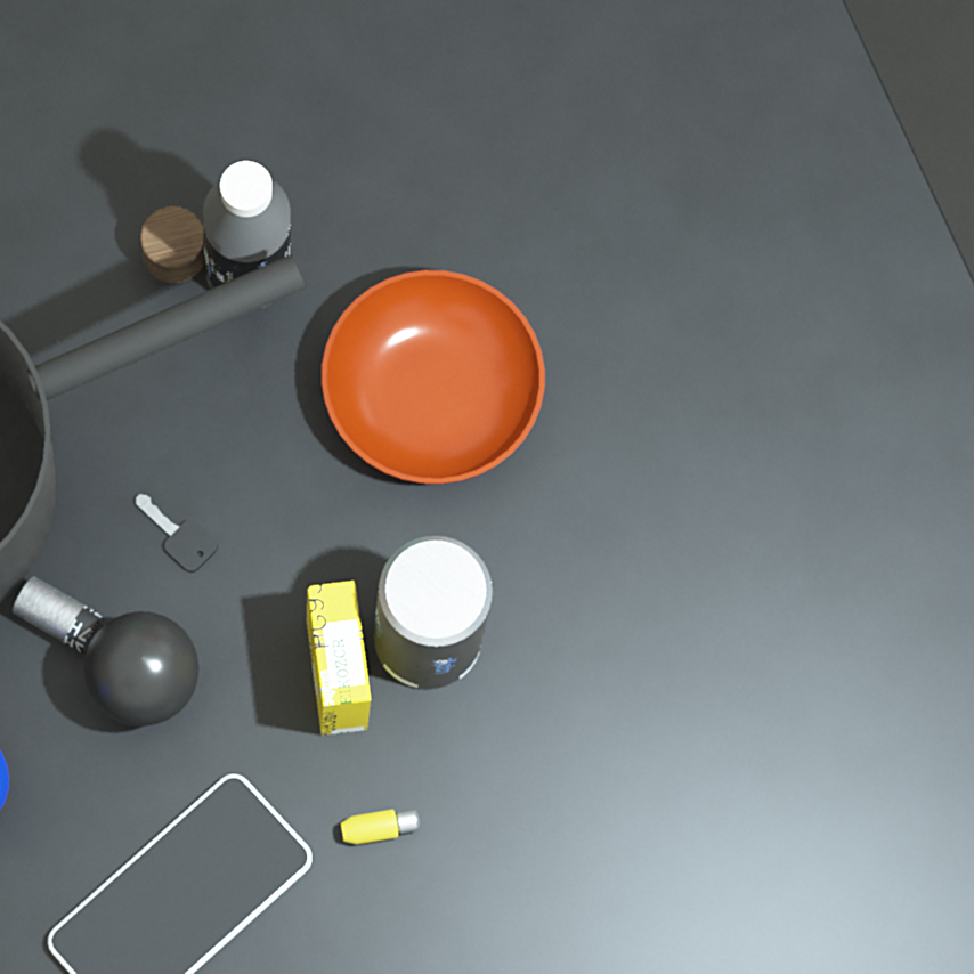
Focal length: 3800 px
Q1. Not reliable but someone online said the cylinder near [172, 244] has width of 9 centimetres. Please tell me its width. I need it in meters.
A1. 0.04 m

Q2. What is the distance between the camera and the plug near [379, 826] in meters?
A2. 2.28 m

